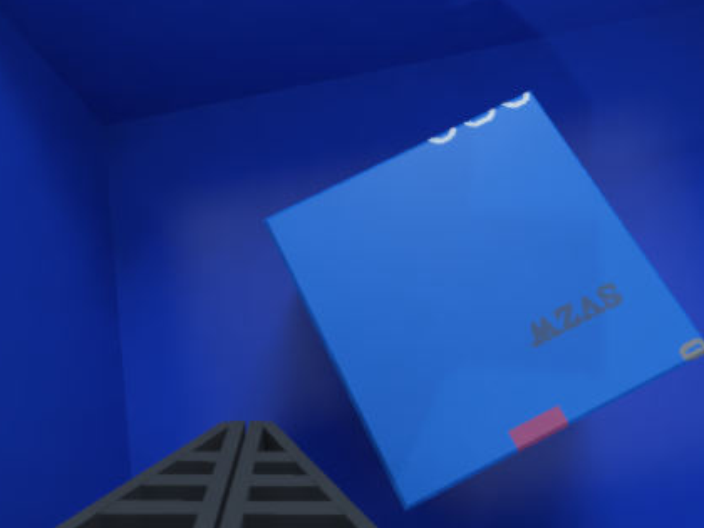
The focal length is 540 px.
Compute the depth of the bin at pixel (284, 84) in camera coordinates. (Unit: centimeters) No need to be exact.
The distance between the lens and the bin at pixel (284, 84) is 18cm.
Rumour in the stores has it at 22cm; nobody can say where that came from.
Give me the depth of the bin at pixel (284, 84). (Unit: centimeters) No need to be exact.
Measured from the camera, the bin at pixel (284, 84) is 18cm away.
